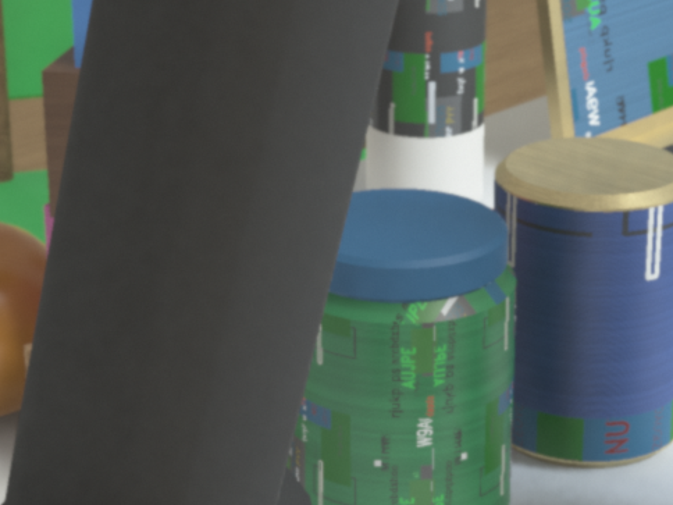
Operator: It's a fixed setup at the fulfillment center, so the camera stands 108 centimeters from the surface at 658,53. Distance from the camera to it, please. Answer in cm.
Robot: 108
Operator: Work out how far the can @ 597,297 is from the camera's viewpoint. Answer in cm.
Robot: 71.9
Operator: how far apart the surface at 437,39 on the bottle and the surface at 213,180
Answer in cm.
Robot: 61.3
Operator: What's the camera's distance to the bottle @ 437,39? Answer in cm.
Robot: 96.8
